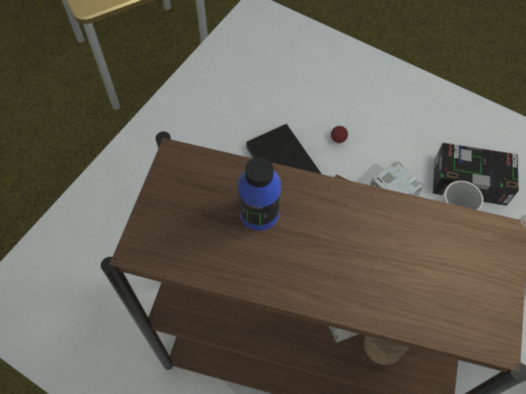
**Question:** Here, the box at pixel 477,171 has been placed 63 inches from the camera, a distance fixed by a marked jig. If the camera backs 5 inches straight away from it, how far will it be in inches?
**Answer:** Going by the figure you gave, it's 68 inches.

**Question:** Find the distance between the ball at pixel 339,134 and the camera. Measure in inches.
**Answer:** The ball at pixel 339,134 is at a depth of 67 inches.

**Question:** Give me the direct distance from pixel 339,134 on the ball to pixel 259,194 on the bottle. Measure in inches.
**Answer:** As the crow flies, pixel 339,134 on the ball to pixel 259,194 on the bottle is 37 inches.

